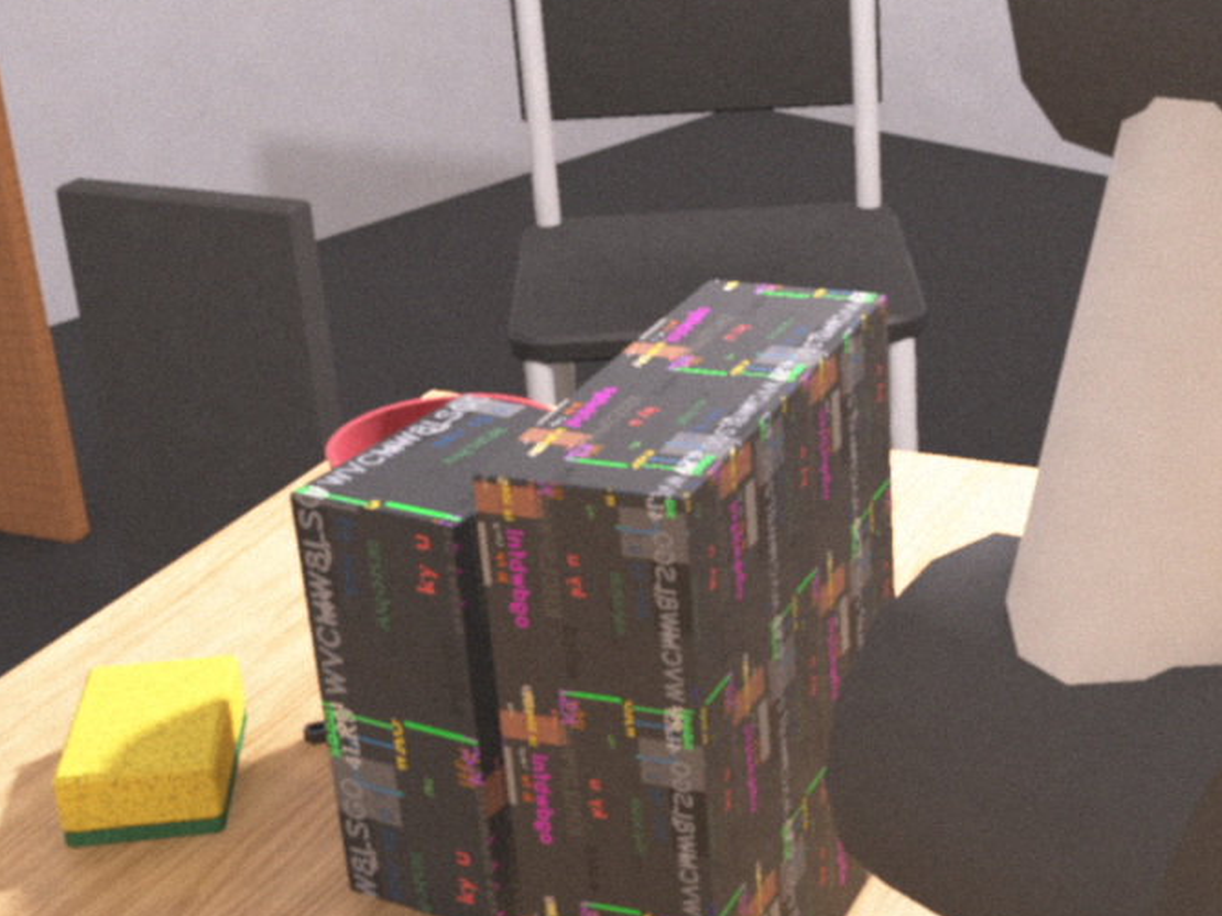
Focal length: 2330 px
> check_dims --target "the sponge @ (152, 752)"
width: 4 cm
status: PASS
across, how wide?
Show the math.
Actual size ≈ 4.0 cm (as stated)
So the width is 4.0 cm.
